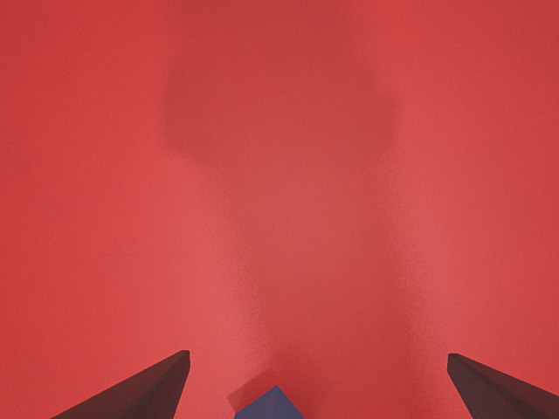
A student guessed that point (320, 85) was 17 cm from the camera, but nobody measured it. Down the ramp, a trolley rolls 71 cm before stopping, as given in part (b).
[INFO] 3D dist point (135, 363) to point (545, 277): 28 cm.
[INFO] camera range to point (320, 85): 22 cm.
